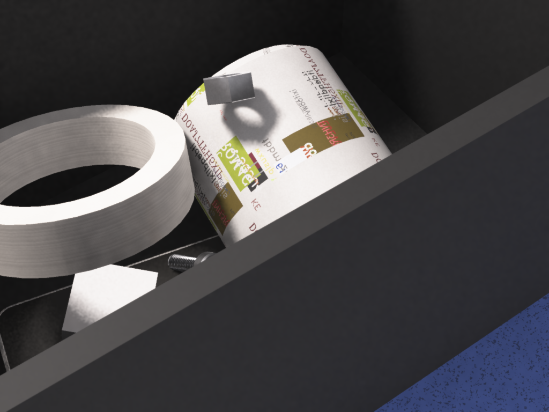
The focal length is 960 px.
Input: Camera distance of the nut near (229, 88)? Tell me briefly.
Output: The depth at the nut near (229, 88) is 37.6 cm.
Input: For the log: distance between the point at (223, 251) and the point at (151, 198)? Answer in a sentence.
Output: The segment joining the point at (223, 251) and the point at (151, 198) has a length of 9.5 cm.
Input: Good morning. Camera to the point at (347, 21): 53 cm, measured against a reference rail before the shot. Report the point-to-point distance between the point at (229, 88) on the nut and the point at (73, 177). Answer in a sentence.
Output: Measured point to point, the point at (229, 88) on the nut and the point at (73, 177) are 15.1 cm apart.
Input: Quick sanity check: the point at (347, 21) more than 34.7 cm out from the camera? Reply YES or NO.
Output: YES.
